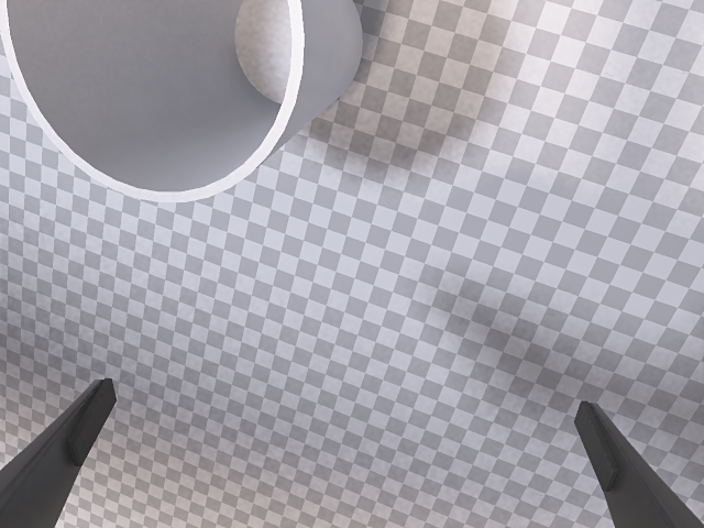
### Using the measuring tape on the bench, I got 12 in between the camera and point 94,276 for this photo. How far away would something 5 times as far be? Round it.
60 in

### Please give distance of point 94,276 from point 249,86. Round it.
6 in

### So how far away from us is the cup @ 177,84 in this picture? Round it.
8 in

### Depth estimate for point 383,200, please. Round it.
10 in

